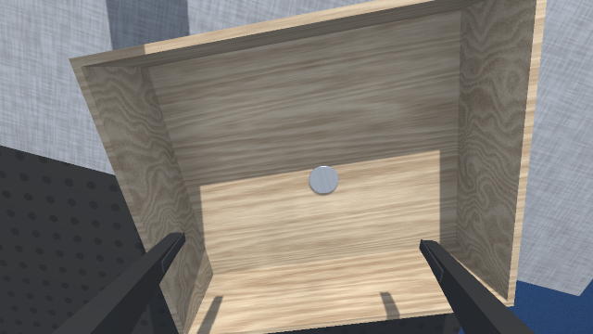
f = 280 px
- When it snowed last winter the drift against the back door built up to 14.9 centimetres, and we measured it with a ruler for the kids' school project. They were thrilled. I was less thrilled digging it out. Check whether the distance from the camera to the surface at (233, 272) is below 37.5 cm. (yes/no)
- Yes.
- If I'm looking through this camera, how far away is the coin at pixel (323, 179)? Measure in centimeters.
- 21.1 cm.
